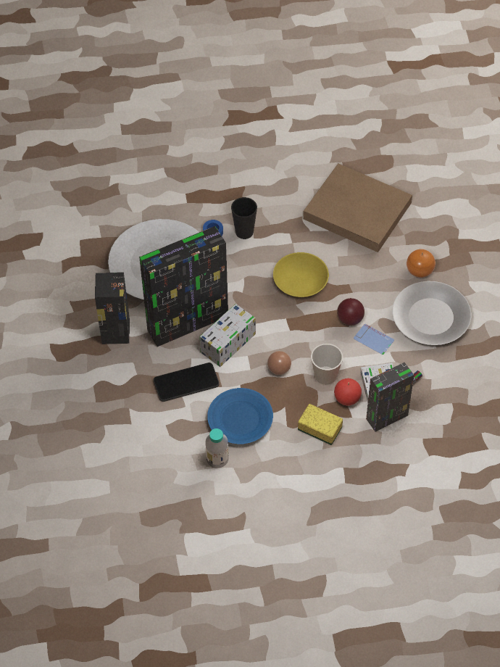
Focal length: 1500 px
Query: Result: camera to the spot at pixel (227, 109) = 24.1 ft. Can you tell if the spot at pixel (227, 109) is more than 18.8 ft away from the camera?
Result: Yes.
